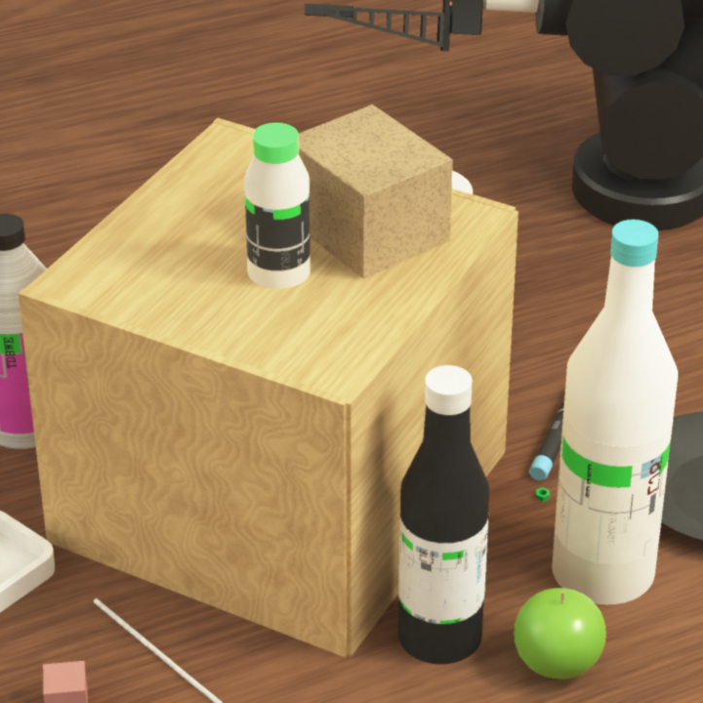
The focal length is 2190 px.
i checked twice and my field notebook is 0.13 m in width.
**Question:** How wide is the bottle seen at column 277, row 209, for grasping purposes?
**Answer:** Something like 0.04 m.

